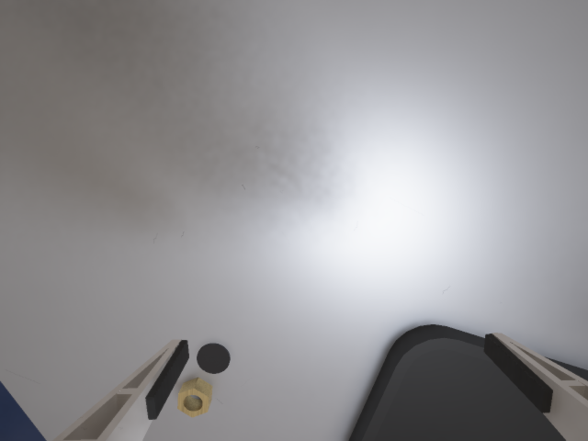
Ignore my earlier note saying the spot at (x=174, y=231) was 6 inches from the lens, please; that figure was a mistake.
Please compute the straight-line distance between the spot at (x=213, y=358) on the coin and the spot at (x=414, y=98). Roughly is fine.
8 inches

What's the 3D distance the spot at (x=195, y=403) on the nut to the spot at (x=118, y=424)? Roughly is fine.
7 inches

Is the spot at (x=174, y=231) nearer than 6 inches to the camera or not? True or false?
False

